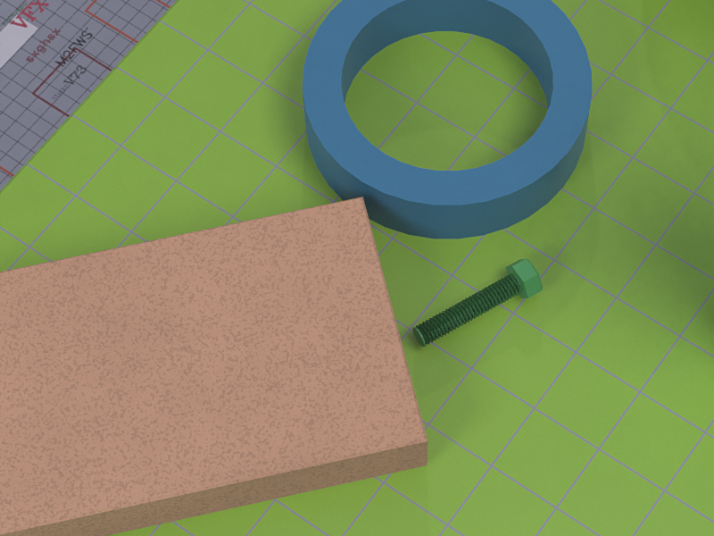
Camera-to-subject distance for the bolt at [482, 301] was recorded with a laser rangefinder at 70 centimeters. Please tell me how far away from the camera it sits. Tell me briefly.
According to the information above, 70 centimeters.

